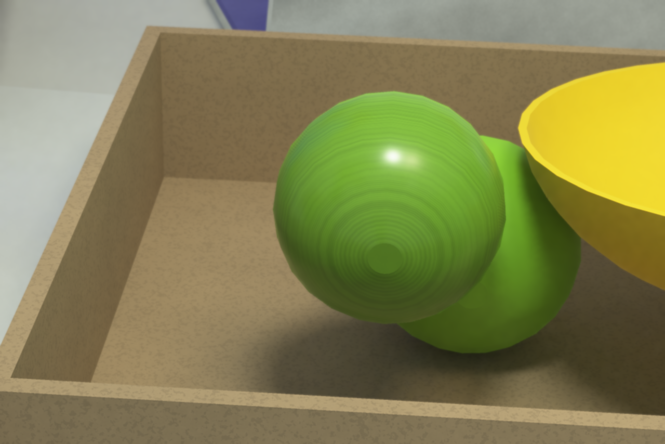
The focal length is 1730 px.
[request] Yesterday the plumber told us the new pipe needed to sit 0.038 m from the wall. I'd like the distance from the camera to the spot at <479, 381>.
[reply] Roughly 0.656 m.
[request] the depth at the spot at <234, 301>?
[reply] Roughly 0.706 m.
